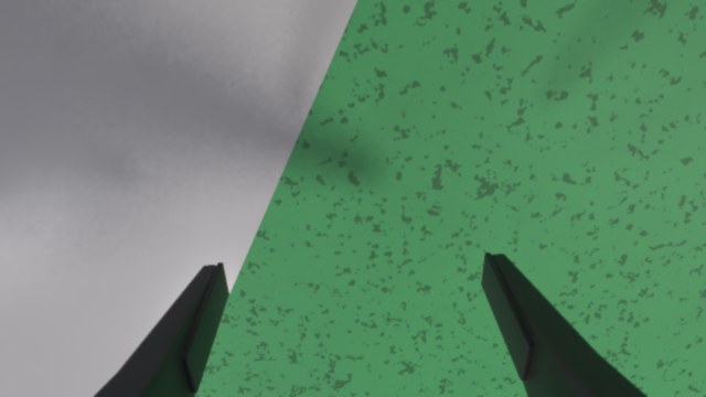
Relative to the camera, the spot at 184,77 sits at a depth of 0.12 meters.
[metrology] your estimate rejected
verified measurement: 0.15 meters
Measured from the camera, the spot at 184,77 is 0.15 meters away.
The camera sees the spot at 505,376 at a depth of 0.21 meters.
